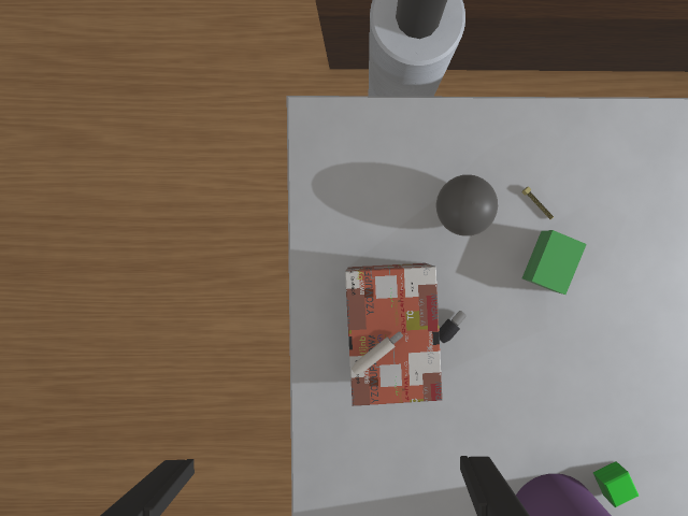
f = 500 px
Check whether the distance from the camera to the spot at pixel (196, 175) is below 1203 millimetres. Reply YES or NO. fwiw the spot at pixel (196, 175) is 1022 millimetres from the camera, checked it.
YES
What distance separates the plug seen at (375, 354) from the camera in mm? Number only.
329
